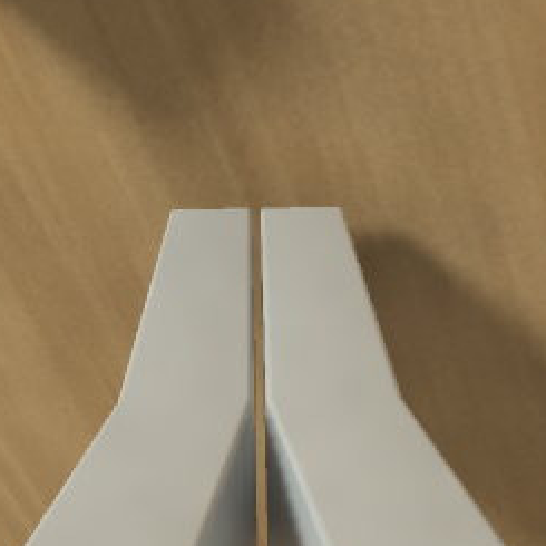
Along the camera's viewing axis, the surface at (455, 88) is 3.1 inches out.
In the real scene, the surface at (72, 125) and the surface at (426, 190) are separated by 1.6 inches, point to point.
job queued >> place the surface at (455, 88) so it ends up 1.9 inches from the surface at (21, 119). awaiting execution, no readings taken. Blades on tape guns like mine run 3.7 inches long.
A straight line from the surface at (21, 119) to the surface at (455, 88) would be 2 inches long.
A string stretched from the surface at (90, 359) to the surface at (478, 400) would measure 2.1 inches.
